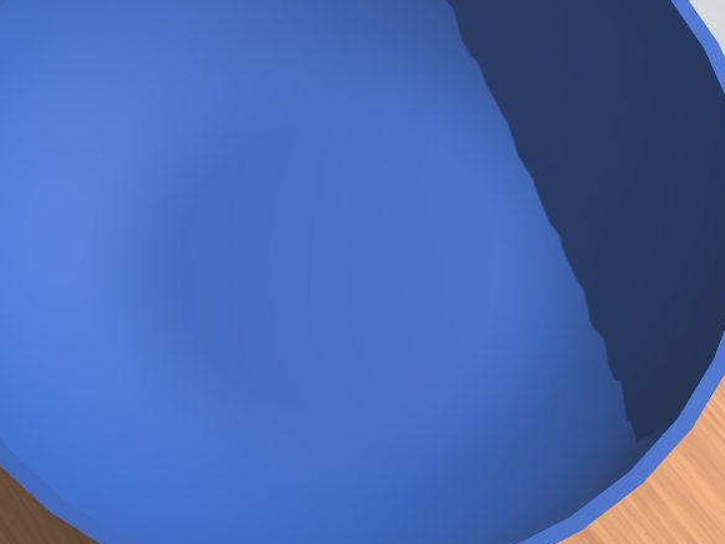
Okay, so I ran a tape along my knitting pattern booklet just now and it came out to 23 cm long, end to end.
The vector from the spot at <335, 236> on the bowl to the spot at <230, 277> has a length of 2.2 cm.
